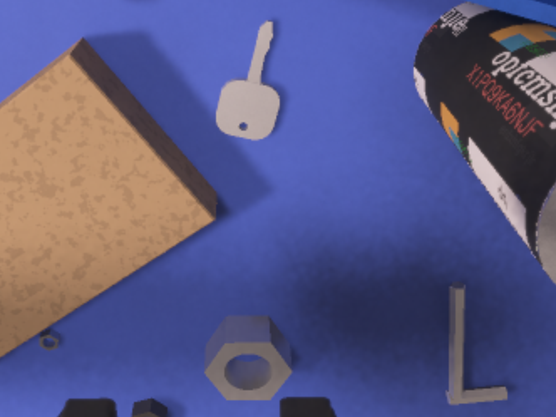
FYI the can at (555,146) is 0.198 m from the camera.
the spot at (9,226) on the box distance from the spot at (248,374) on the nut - 0.177 m
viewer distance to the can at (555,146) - 0.198 m
